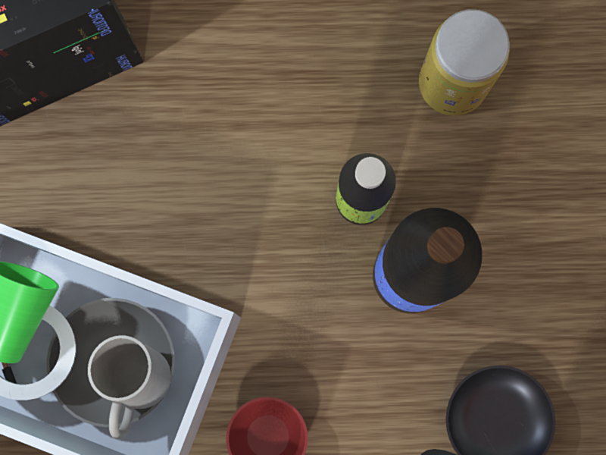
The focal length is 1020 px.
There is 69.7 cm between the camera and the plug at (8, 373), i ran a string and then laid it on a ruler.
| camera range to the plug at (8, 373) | 69.7 cm. |
